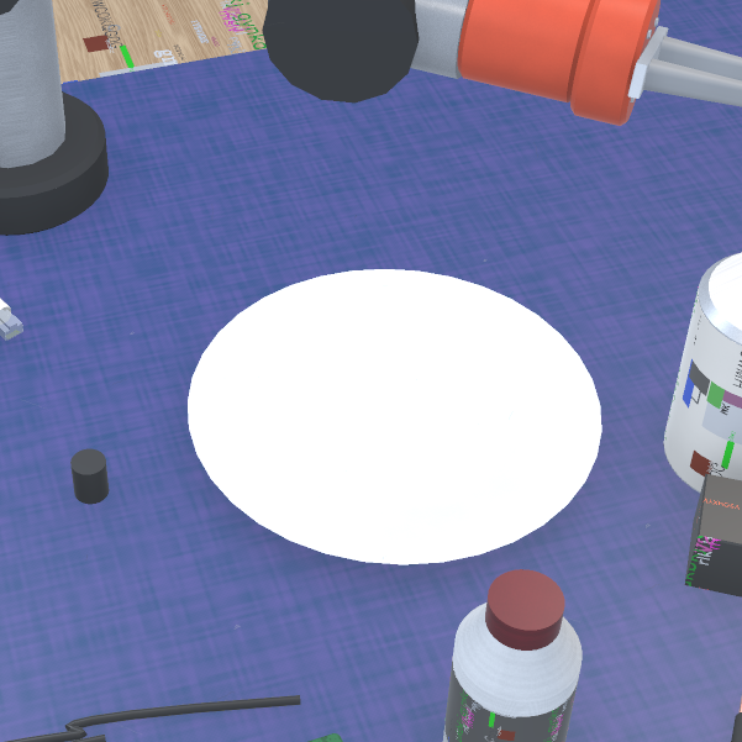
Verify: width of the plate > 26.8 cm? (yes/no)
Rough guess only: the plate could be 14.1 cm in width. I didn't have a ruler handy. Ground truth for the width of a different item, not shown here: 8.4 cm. no
